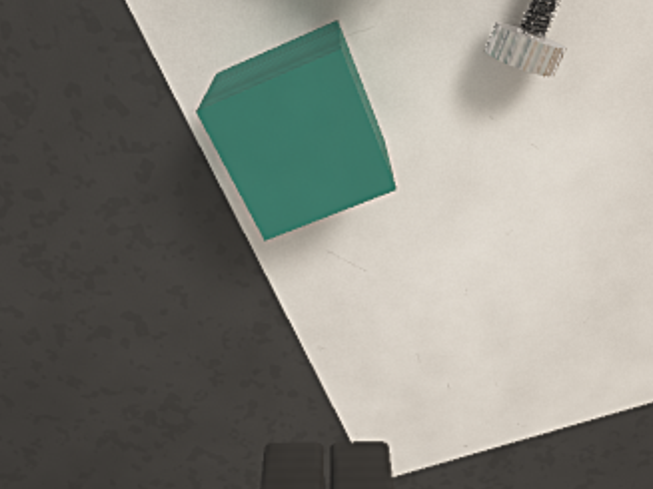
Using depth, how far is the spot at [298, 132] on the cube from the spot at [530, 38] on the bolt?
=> approximately 7.7 centimeters
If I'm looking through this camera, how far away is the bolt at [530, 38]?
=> approximately 21 centimeters
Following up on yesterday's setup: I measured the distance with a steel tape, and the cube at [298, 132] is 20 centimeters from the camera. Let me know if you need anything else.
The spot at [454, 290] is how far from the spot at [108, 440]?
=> approximately 17.4 centimeters
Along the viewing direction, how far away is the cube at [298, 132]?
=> 20 centimeters
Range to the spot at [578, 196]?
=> approximately 25.8 centimeters
